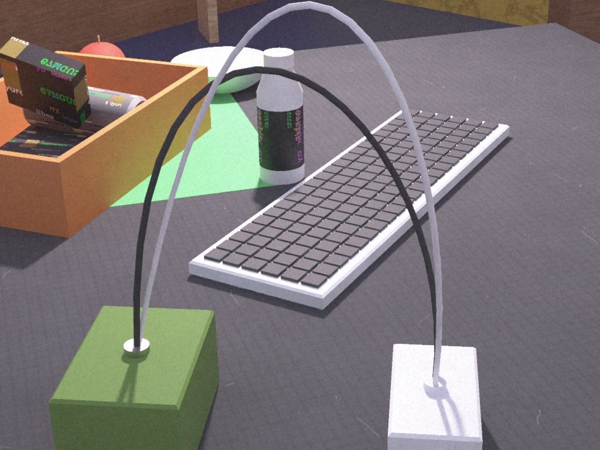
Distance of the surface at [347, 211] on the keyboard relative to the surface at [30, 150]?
Measured in 3D, the distance from the surface at [347, 211] on the keyboard to the surface at [30, 150] is 35.4 cm.
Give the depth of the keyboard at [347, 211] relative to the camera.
The z-distance from the camera to the keyboard at [347, 211] is 95.8 cm.
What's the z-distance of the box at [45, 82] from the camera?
The box at [45, 82] has a depth from the camera of 104.3 cm.
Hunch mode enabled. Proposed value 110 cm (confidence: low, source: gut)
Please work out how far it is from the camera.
The z-distance from the camera to the box at [45, 82] is 104.3 cm.
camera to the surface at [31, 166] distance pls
Along the camera's viewing axis, the surface at [31, 166] is 93.8 cm out.
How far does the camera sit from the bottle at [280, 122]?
The bottle at [280, 122] is at a depth of 102.8 cm.
